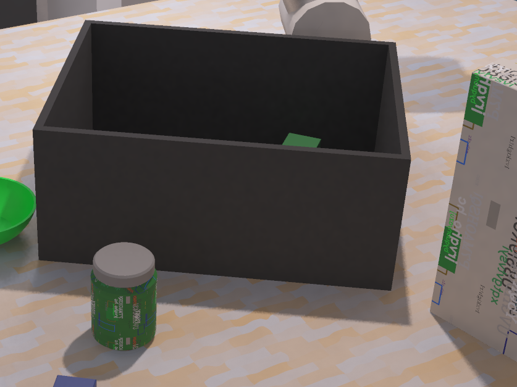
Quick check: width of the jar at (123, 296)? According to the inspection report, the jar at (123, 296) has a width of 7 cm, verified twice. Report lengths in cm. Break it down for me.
Real size = 7.0 cm (your figure)
Answer: 7.0 cm
